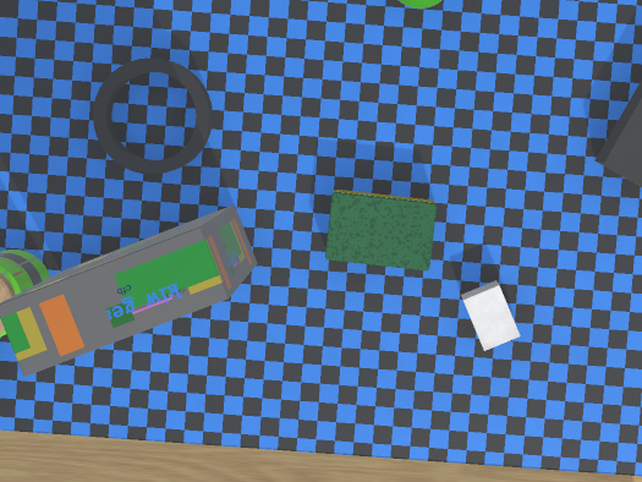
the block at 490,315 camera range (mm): 1096
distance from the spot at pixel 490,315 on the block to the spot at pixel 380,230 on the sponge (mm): 118
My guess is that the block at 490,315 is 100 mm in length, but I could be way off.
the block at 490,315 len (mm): 50
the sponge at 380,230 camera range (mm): 1084
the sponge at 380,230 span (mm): 87
